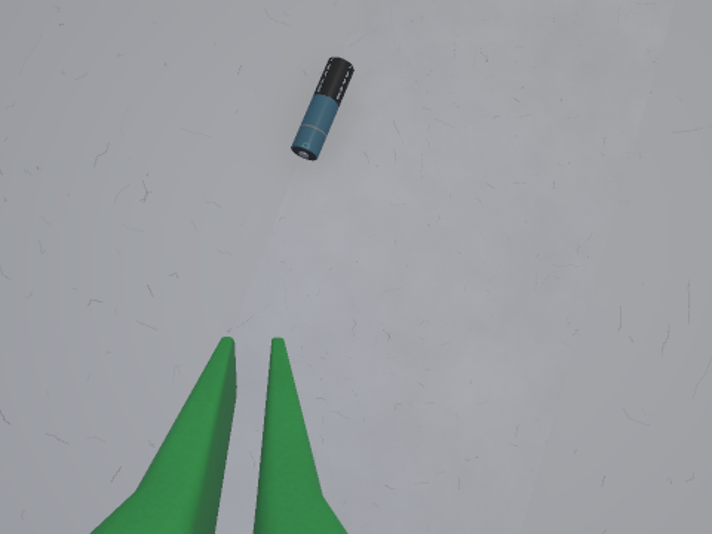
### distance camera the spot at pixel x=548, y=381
About 13.7 inches

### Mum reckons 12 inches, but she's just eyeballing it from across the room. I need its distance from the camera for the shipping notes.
About 13.7 inches

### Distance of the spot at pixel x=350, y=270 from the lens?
About 13.4 inches

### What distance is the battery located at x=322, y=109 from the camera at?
About 13.1 inches

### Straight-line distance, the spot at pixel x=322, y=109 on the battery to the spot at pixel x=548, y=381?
About 8.7 inches

